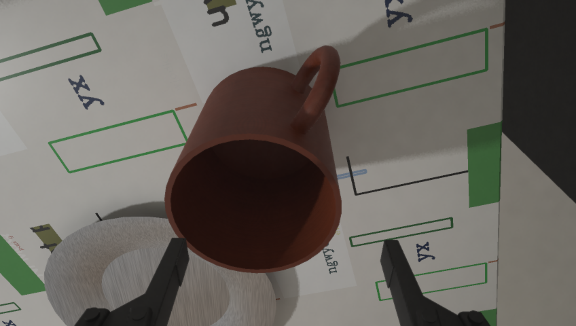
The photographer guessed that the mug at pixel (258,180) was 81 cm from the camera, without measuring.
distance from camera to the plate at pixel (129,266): 35 cm
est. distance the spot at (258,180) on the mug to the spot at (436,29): 16 cm
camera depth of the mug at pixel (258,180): 29 cm
